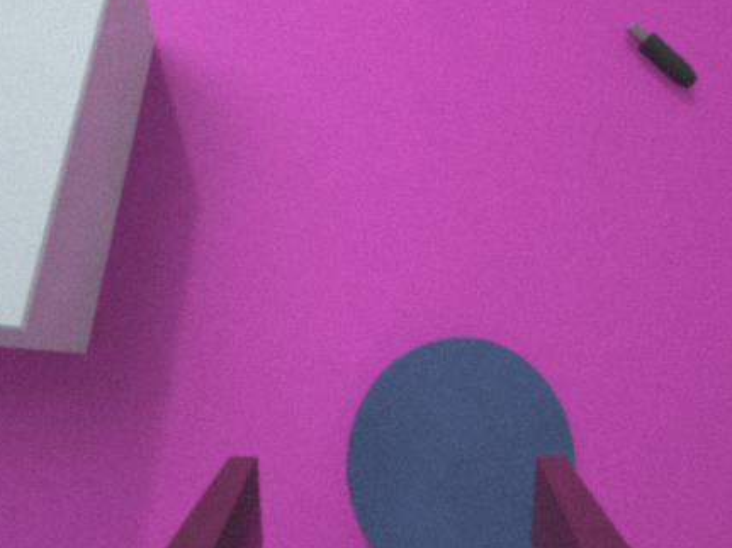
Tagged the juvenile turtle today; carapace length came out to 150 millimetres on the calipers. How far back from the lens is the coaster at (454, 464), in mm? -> It's roughly 177 millimetres from the lens.
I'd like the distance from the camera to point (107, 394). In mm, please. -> It's roughly 161 millimetres from the lens.
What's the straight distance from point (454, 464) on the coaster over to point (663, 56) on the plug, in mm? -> Somewhere around 217 millimetres.
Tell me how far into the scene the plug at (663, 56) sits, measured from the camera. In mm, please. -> It's 245 millimetres away.
